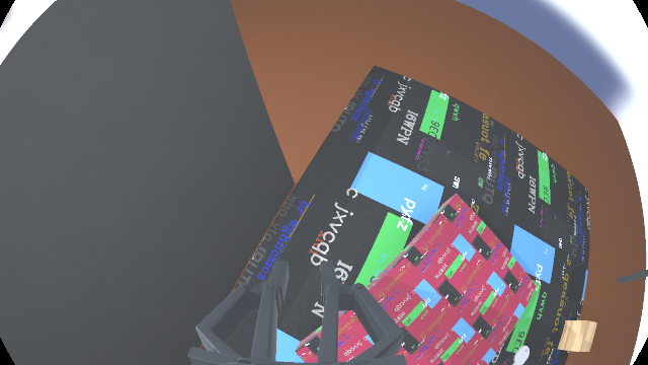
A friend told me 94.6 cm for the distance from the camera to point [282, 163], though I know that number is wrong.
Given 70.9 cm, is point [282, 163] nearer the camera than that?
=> no
